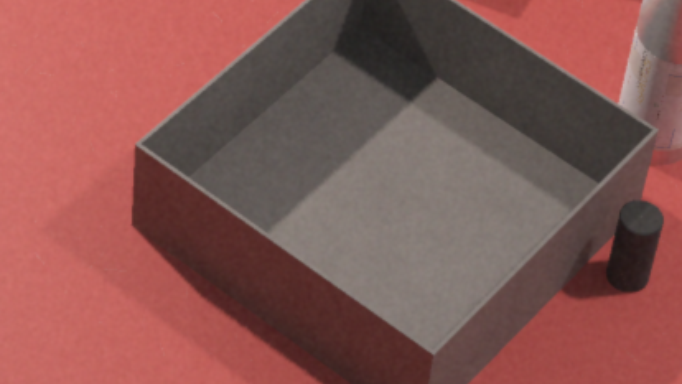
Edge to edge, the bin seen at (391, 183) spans 0.8 feet.
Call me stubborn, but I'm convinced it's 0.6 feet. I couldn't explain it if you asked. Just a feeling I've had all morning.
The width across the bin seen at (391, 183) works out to 0.8 feet.
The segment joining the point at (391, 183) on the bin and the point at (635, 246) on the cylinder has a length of 0.6 feet.
